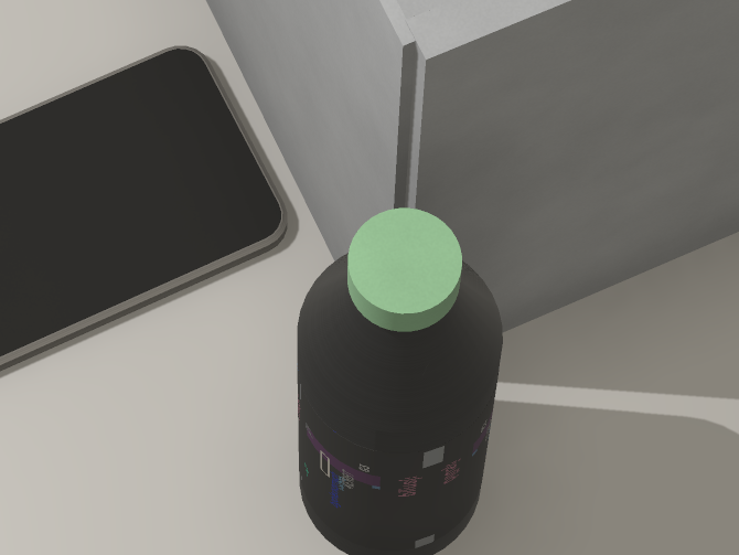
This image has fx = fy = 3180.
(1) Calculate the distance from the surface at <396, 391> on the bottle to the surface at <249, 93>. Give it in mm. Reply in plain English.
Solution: Straight line: 213 millimetres.
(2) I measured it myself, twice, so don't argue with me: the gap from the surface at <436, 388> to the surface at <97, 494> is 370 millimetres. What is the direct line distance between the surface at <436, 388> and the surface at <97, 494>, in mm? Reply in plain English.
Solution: No need to estimate: it's 370 millimetres.
